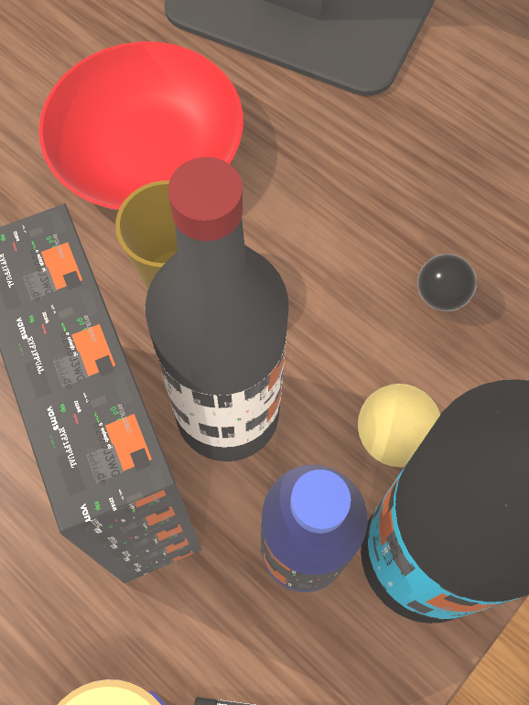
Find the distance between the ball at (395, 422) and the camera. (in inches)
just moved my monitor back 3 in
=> It's 22 in away.
